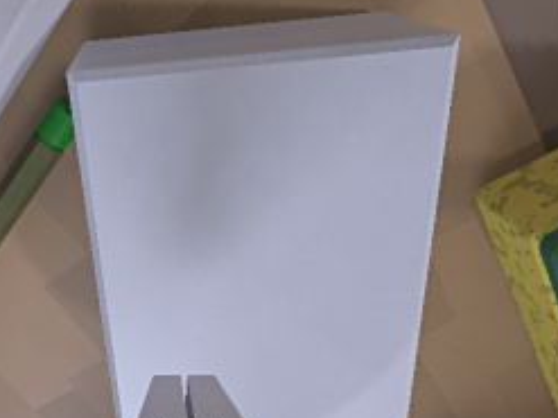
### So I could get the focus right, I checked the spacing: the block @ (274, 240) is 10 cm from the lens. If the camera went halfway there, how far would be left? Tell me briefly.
Going by the figure you gave, it's 5 cm.

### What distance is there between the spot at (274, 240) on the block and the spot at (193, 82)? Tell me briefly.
It comes to 2.7 cm.

